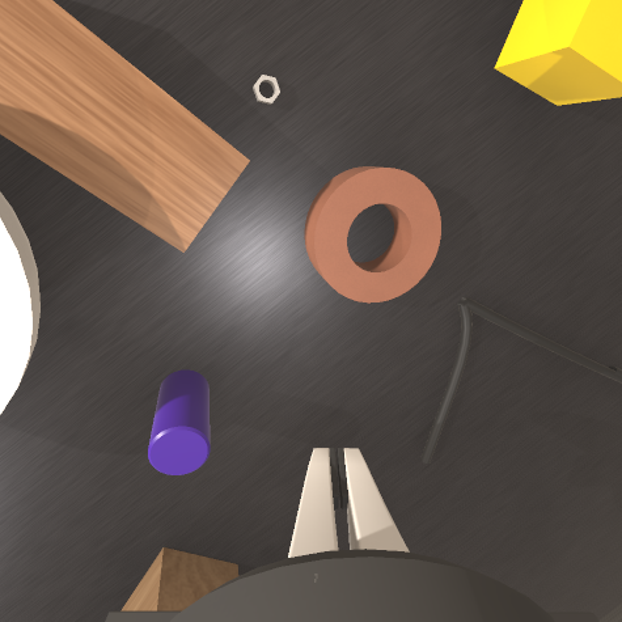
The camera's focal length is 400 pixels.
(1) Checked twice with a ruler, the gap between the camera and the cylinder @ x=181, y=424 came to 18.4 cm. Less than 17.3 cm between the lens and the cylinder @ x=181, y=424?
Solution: No
